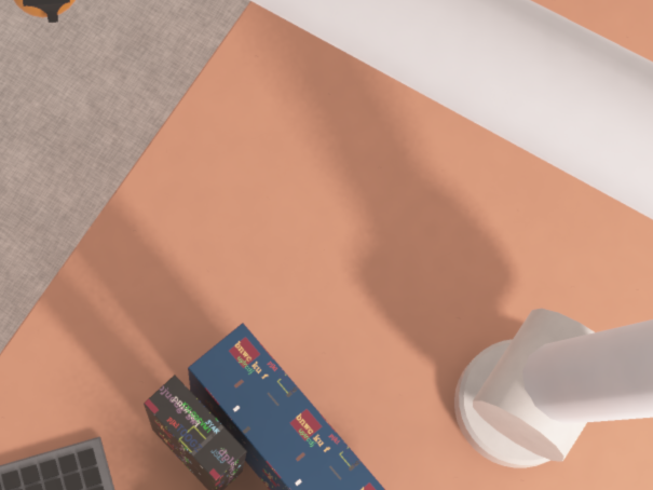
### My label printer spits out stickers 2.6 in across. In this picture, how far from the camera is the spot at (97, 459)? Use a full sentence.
The distance between the lens and the spot at (97, 459) is 52.2 in.

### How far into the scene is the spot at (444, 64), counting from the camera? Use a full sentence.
The camera is separated from the spot at (444, 64) by 29.6 in.

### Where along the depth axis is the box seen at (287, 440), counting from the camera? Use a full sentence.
The range from the camera to the box seen at (287, 440) is 47.1 in.

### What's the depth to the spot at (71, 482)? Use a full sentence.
The spot at (71, 482) sits 51.8 in from the camera.

